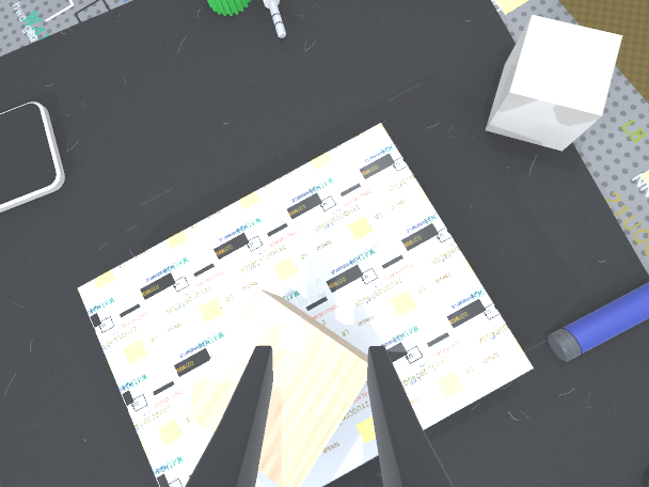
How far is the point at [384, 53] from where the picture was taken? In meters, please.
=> I'd estimate 0.326 m.
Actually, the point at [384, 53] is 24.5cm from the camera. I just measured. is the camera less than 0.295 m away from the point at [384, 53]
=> Yes
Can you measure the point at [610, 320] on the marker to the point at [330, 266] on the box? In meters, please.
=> I get 0.127 m.
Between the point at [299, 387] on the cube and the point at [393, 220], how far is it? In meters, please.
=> It comes to 0.089 m.
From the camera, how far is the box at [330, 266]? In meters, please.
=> 0.198 m.
